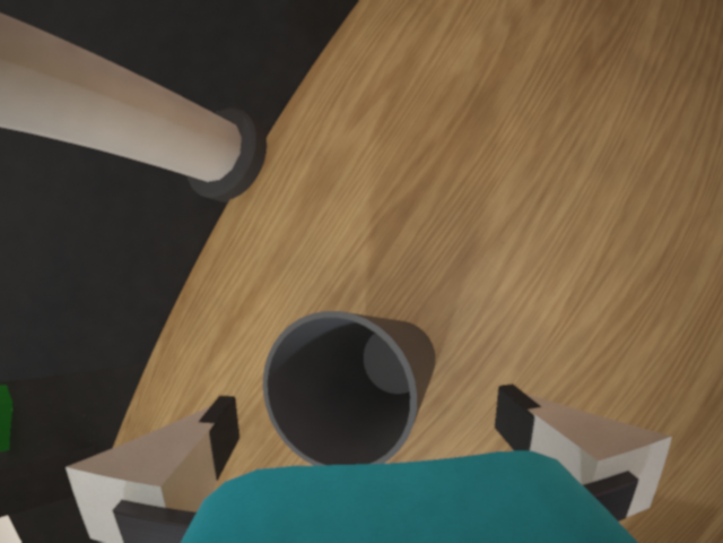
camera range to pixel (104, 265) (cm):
59
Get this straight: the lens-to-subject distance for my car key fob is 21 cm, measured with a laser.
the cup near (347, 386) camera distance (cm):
25
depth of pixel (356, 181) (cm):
30
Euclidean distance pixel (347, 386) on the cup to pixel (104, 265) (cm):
57
